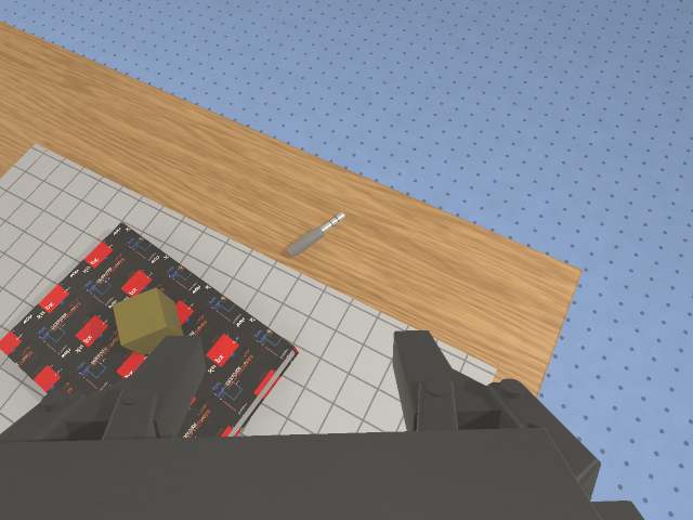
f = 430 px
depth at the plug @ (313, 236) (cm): 42
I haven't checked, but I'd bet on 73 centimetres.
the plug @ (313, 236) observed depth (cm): 42
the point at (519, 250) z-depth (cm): 42
